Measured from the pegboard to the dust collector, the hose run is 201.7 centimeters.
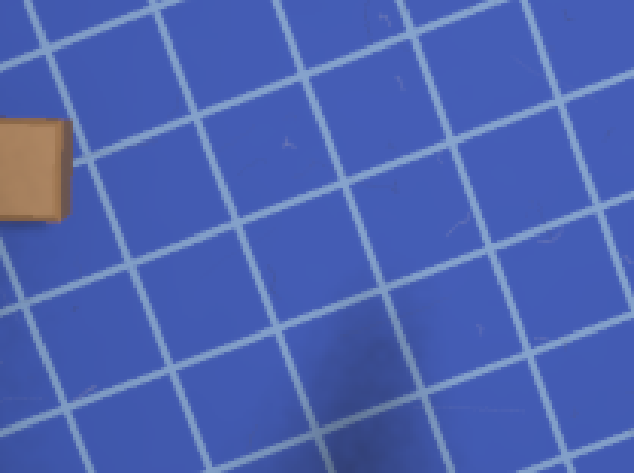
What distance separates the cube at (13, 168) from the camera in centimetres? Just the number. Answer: 19
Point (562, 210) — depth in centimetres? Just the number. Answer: 22.2
